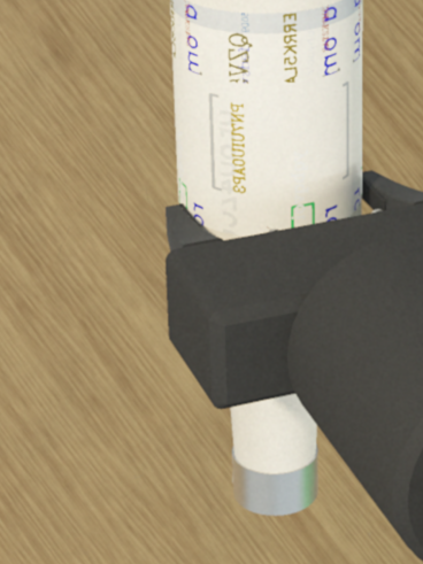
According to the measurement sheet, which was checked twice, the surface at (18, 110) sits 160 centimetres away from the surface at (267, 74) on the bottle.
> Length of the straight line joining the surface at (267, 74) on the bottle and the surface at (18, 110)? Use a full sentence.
Going straight from the surface at (267, 74) on the bottle to the surface at (18, 110) covers 160 centimetres.
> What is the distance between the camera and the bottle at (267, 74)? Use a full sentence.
Measured from the camera, the bottle at (267, 74) is 68.6 centimetres away.
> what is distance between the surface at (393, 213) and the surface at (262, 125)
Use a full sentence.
The vector from the surface at (393, 213) to the surface at (262, 125) has a length of 5.4 centimetres.
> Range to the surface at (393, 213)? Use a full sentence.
The surface at (393, 213) sits 69 centimetres from the camera.
